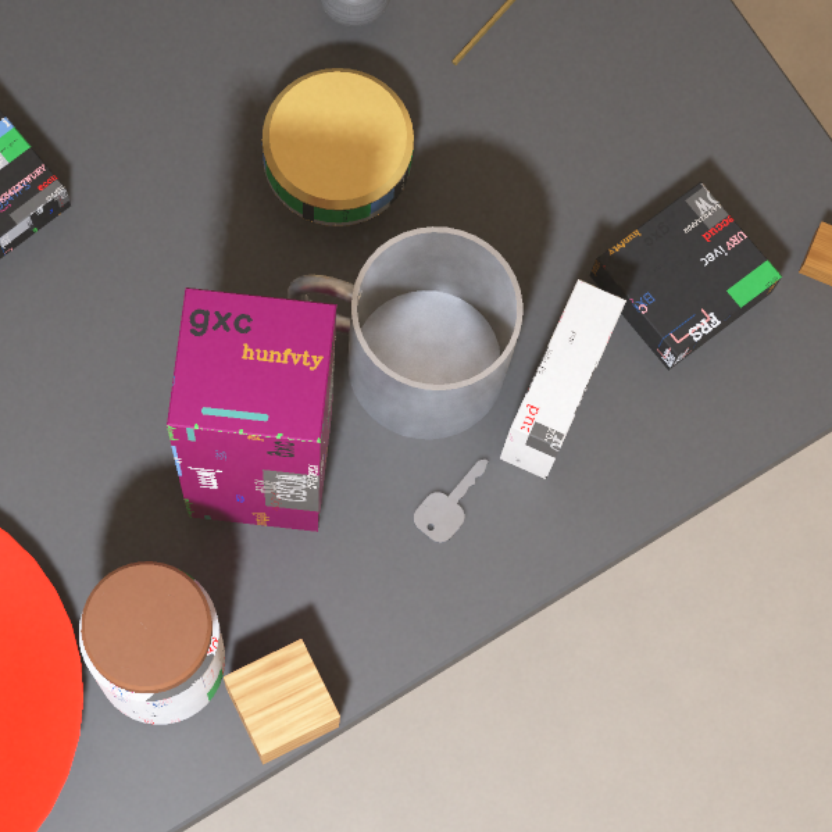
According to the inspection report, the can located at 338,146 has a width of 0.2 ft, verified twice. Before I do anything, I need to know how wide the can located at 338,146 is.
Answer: 0.2 ft
